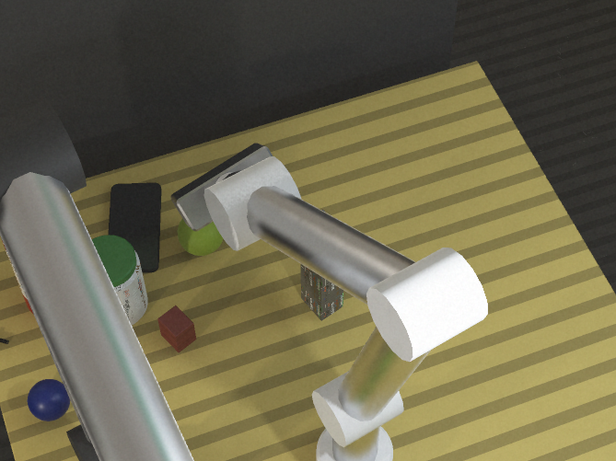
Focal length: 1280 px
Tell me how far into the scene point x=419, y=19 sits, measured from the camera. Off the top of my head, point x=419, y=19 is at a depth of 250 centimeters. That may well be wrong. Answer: 211.7 centimeters.
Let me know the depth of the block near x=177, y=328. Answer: 175.5 centimeters.
